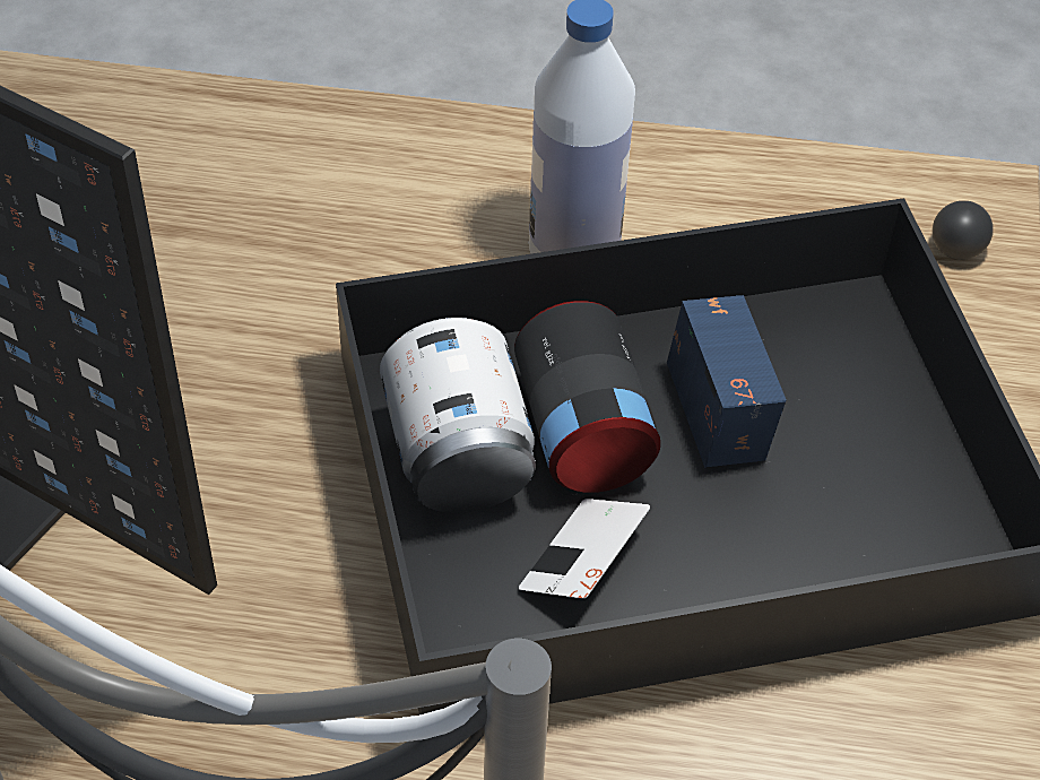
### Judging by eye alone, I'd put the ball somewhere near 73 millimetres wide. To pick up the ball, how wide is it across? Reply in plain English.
Roughly 42 millimetres.

